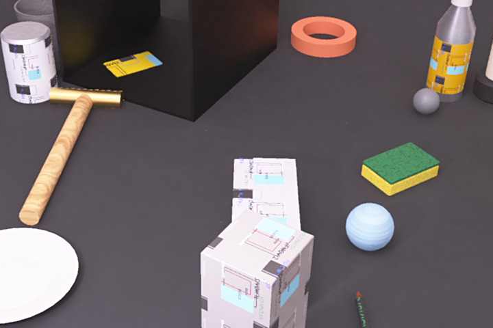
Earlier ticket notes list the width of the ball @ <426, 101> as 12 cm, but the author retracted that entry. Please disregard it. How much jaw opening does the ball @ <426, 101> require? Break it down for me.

Distance from the camera ≈ 116.1 cm
Edges: (413, 101), (439, 101)
Apparent span = 439 - 413 = 26 px
Focal length ≈ 760 px
True span = distance from the camera * apparent span / focal length = 116.1 * 26 / 760 = 4.0 cm
